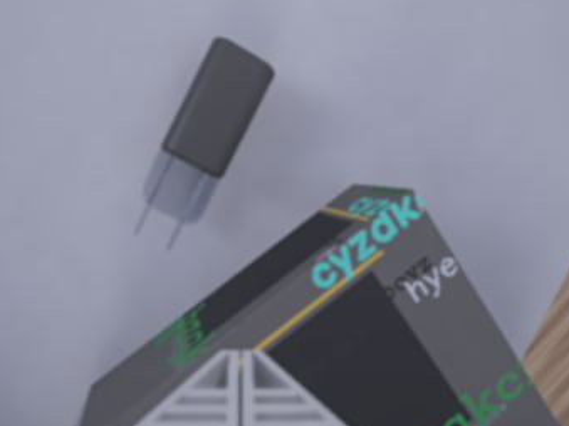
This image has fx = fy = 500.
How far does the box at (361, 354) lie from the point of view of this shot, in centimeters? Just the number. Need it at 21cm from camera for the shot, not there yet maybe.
15.4

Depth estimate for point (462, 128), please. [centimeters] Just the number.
20.9

